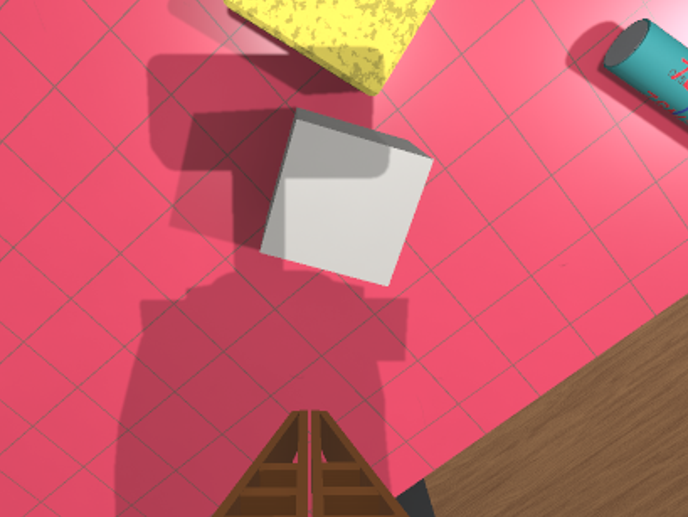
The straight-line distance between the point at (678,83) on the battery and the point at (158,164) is 20.3 cm.
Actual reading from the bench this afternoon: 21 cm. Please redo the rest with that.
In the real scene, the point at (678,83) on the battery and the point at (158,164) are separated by 21 cm, point to point.
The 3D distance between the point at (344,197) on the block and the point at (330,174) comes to 1 cm.
